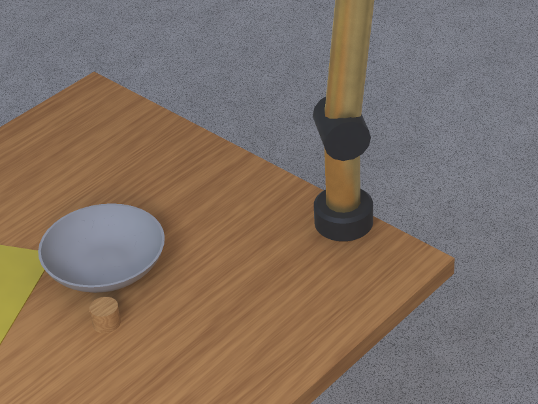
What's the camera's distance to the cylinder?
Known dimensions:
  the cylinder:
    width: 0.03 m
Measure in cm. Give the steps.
True size = 3.0 cm (from the question)
Edge pixels: (91, 317), (119, 312)
Size in pixels = sqrt((119 - 91)^2 + (317 - 312)^2) = 28 px
Focal length ≈ 1330 px
Distance from the camera = focal length * true size / size in pixels = 1330 * 3.0 / 28 = 142.5 cm
